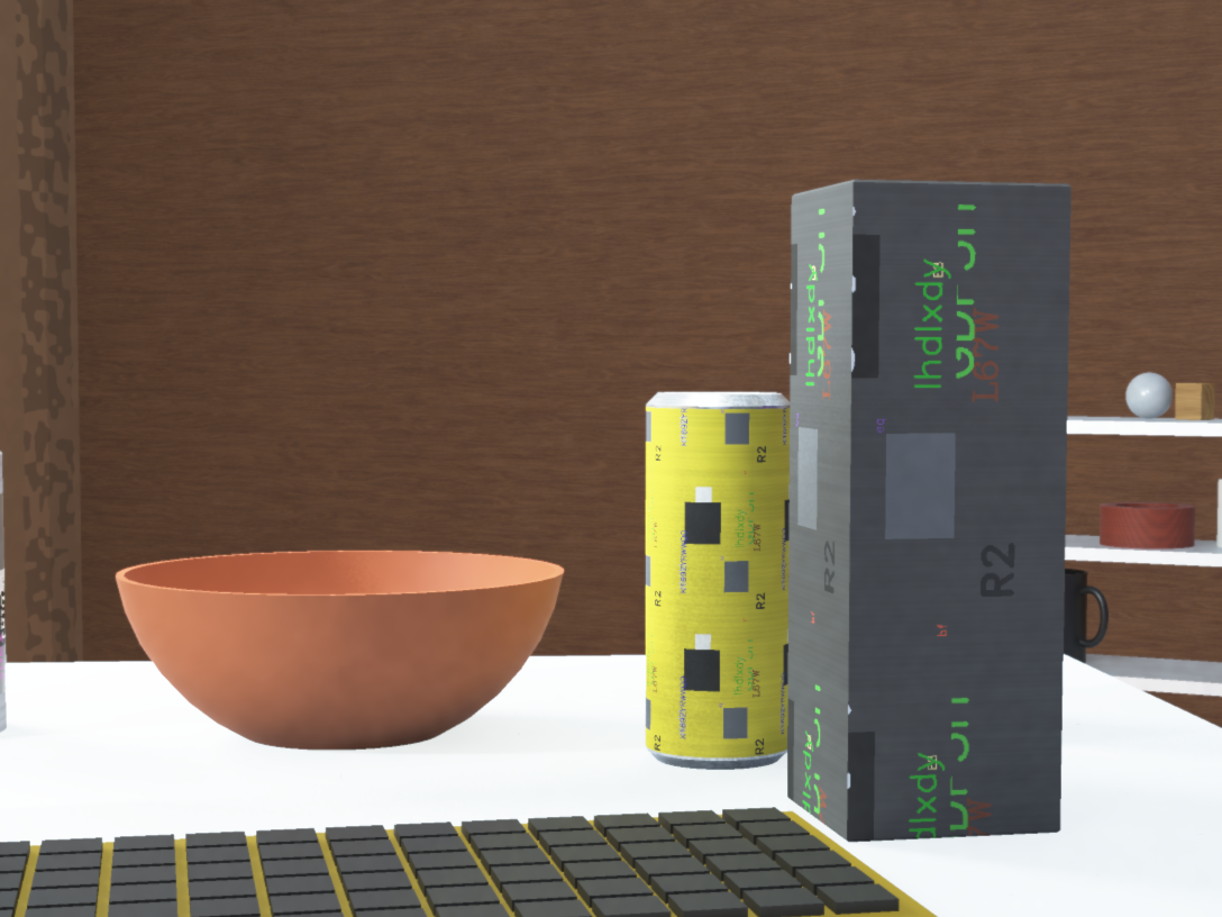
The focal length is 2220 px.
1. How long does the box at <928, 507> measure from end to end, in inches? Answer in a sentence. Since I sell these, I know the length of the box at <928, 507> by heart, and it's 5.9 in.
The overall length of the box at <928, 507> works out to 5.9 in.
